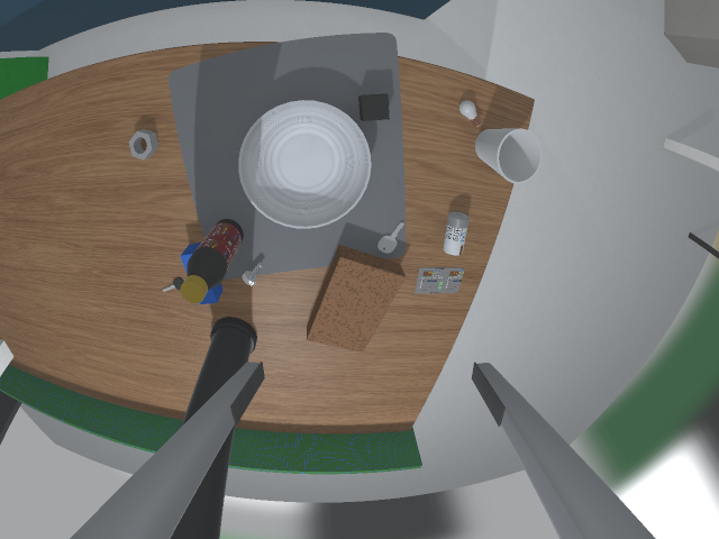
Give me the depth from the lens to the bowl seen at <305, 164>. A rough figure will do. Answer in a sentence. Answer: The bowl seen at <305, 164> is at a depth of 39 cm.
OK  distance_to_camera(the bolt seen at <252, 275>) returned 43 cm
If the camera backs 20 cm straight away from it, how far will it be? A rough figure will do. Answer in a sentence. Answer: That comes to 63 cm.
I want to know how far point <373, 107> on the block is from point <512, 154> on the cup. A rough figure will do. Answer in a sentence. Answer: As the crow flies, point <373, 107> on the block to point <512, 154> on the cup is 21 cm.
